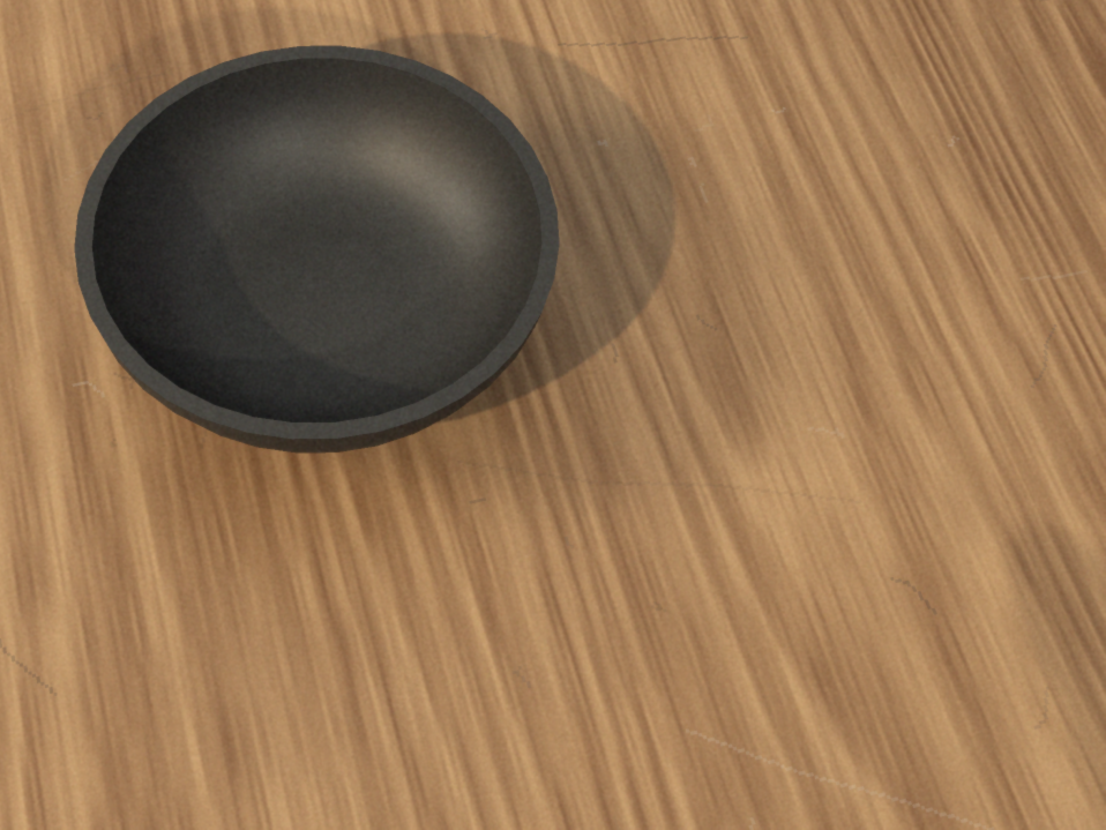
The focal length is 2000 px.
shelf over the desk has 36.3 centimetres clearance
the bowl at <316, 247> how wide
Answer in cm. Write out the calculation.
Depth: about 33.9 cm
Edges: (75, 255), (559, 242)
Size in the image = sqrt((559 - 75)^2 + (255 - 242)^2) = 484 px
Real size = depth * size in the image / focal length = 33.9 * 484 / 2000 = 8.2 cm
